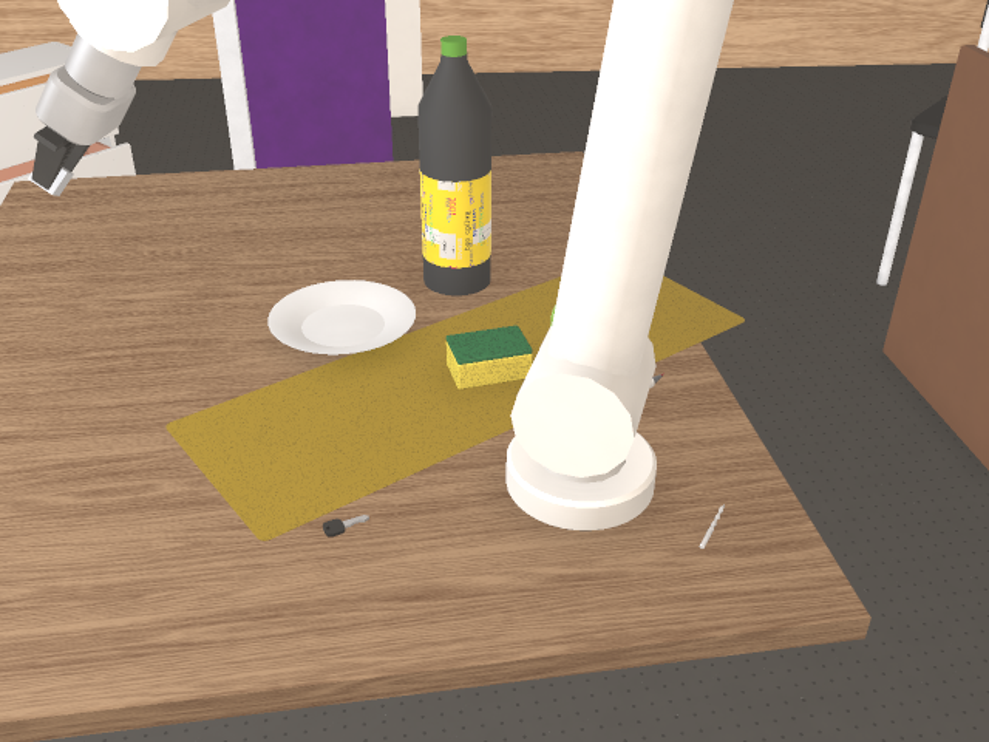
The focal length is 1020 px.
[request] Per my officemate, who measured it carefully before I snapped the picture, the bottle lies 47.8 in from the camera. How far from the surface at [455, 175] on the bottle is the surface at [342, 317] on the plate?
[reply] 8.7 in.
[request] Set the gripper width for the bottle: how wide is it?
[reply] 3.3 in.
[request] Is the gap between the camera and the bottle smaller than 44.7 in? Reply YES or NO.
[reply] NO.
